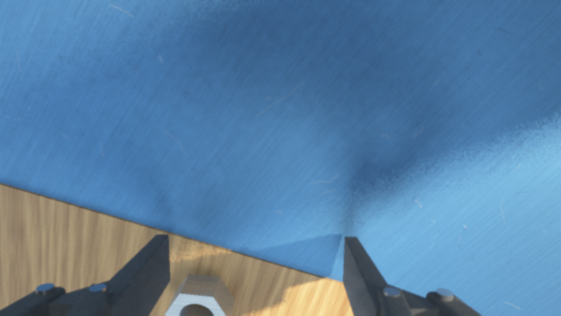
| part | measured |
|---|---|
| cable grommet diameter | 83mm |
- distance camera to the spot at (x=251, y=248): 170mm
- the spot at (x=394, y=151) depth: 147mm
